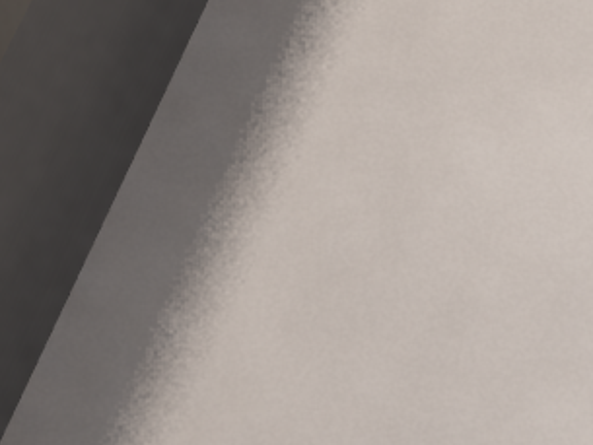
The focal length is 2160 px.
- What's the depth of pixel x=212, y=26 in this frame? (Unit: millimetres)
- 354 mm
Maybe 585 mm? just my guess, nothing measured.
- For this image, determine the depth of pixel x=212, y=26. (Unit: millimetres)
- 354 mm
